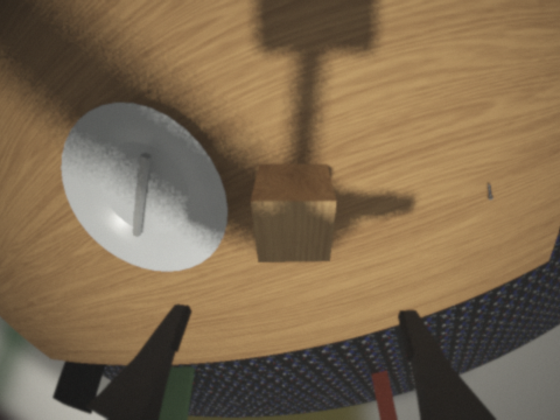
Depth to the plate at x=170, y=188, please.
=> about 19.9 centimetres
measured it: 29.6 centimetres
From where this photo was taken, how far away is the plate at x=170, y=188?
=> 29.6 centimetres
